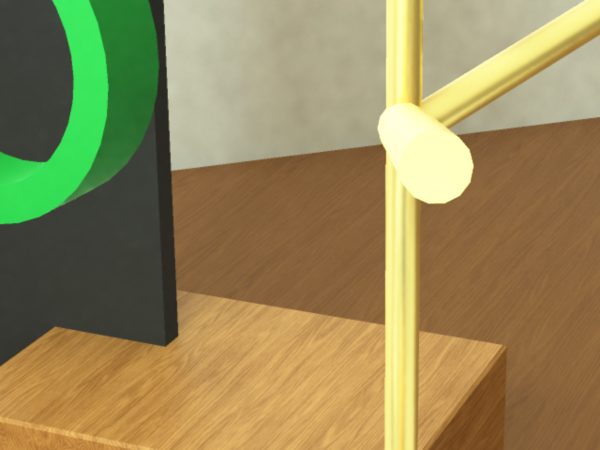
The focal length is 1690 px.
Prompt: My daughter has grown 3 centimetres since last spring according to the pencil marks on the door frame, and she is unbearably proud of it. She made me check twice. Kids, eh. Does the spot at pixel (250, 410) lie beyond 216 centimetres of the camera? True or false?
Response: False

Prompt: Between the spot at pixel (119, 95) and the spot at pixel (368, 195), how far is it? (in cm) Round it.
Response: 277 centimetres

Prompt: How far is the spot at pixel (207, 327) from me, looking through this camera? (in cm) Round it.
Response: 205 centimetres

